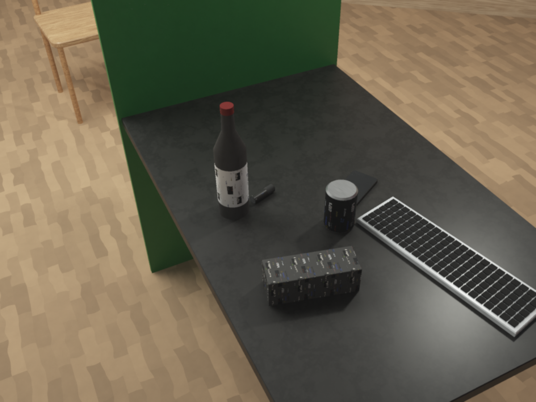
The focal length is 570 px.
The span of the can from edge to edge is 7cm.
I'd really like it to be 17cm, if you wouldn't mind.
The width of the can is 7cm.
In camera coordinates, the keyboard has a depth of 126cm.
